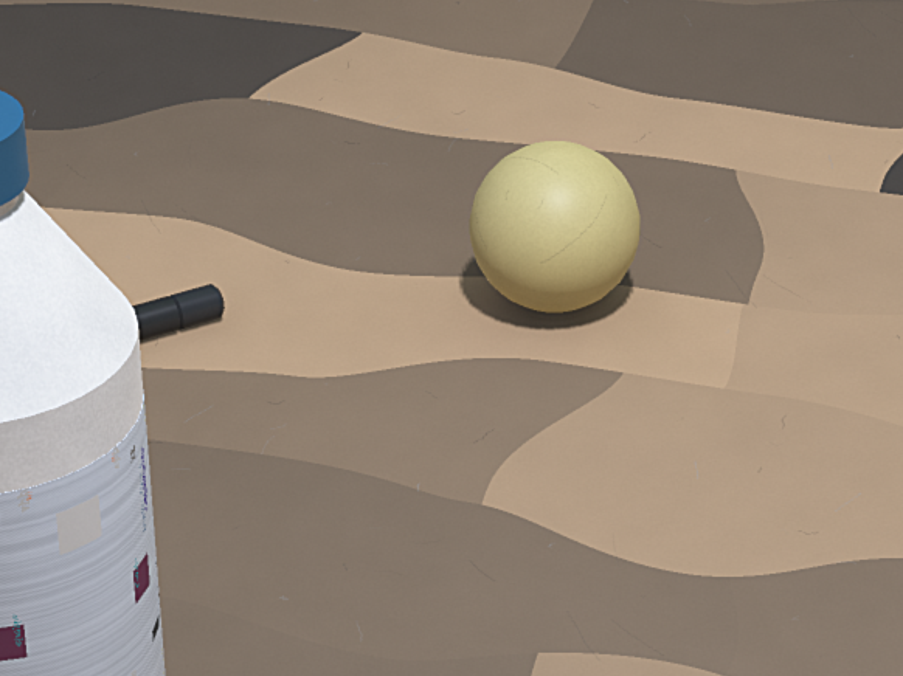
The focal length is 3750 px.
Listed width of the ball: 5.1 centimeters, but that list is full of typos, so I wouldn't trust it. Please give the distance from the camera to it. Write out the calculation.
Actual span ≈ 4.1 cm
Endpoints: (470, 227), (638, 227)
Span in the image = 638 − 470 = 168 px
Distance from the camera = focal length × actual span / span in the image = 3750 × 4.1 / 168 = 91.5 cm
